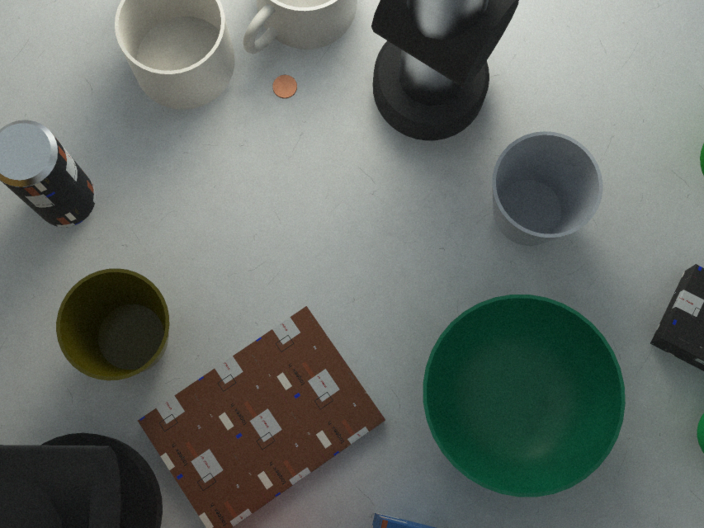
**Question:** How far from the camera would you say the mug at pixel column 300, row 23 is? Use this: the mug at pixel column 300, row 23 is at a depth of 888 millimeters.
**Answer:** 888 millimeters

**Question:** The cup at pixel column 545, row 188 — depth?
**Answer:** 911 millimeters

